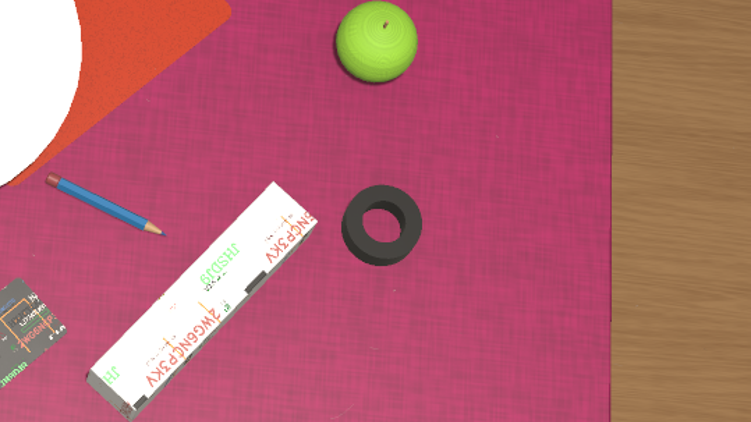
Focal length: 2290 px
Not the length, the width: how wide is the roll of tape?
The true width of the roll of tape is 0.05 metres.
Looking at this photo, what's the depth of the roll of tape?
Relative to the camera, the roll of tape sits at a depth of 1.67 metres.
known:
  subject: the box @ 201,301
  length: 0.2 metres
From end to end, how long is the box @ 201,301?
The longest visible dimension of the box @ 201,301 is 0.2 metres.
